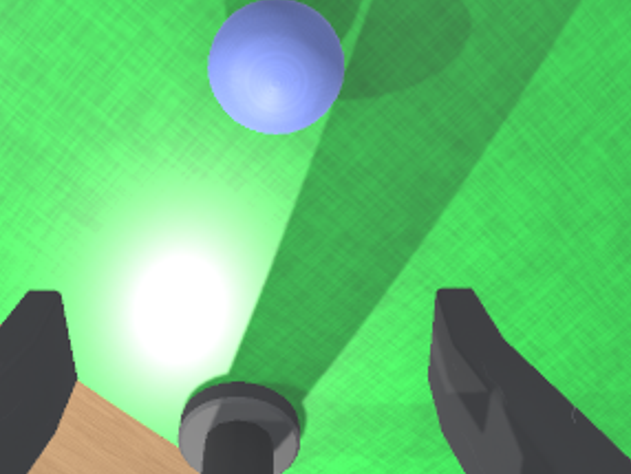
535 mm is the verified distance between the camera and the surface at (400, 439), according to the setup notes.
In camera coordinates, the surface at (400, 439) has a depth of 535 mm.
